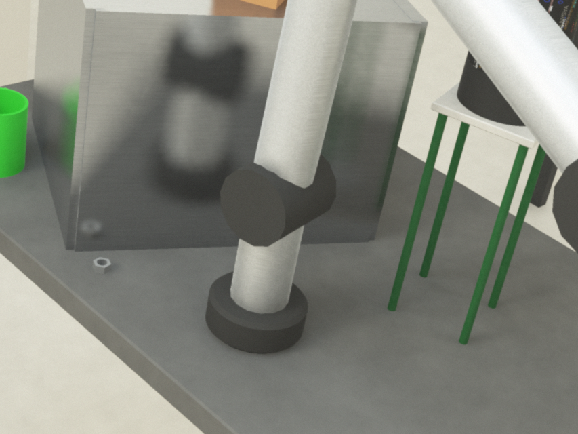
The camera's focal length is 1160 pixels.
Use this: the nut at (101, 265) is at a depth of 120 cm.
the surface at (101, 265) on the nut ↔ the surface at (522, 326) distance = 45.1 cm
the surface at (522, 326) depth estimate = 125.1 cm
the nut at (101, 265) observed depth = 120 cm
